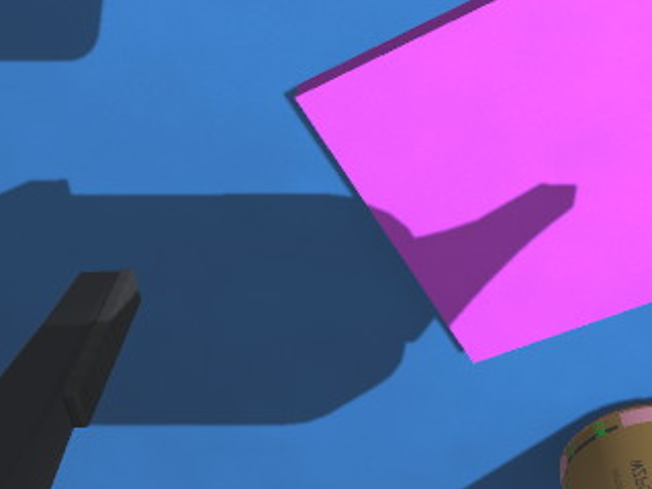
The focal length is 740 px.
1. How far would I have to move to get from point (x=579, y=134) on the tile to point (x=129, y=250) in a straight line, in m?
0.113 metres.
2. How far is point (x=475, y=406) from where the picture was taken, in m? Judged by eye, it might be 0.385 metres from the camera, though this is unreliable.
0.219 metres.
